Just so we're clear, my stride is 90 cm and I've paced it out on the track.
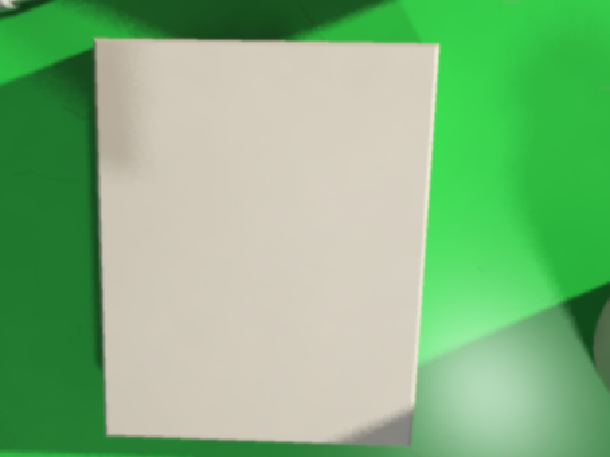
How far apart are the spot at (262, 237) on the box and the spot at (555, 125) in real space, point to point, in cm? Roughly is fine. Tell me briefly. 8 cm or so.
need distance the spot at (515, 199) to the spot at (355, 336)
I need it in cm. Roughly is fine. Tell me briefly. Close to 6 cm.
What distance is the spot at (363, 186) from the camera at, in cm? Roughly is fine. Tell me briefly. Estimated at 19 cm.
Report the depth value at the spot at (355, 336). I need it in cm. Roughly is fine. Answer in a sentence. I'd estimate 20 cm.
